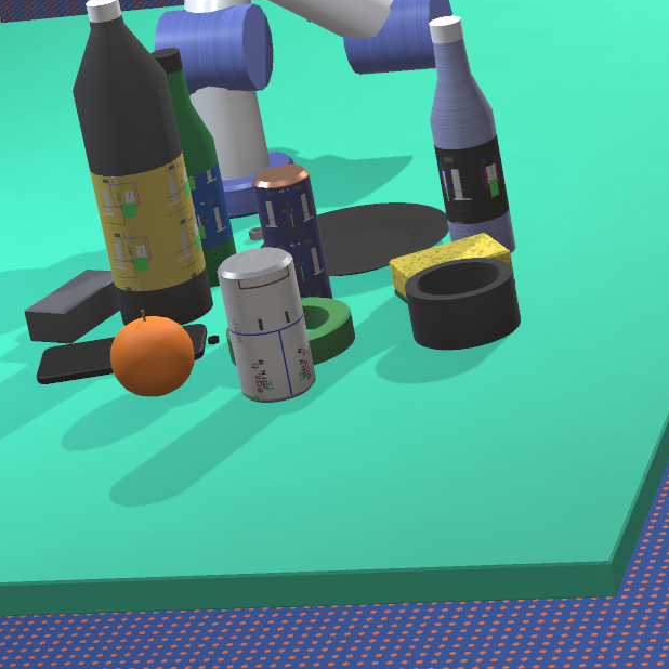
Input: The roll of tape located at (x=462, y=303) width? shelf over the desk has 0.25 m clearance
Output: approx. 0.09 m
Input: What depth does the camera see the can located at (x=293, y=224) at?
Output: approx. 2.78 m
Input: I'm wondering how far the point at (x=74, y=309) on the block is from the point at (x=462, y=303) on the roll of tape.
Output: approx. 0.41 m
